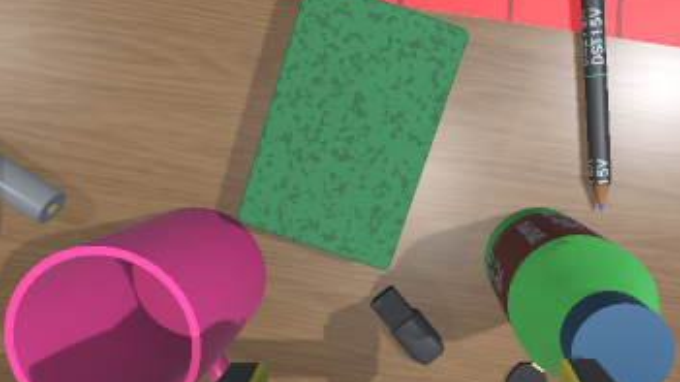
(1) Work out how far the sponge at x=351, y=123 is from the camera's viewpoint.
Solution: ~24.5 cm
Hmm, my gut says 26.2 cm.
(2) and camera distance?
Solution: ~24.5 cm
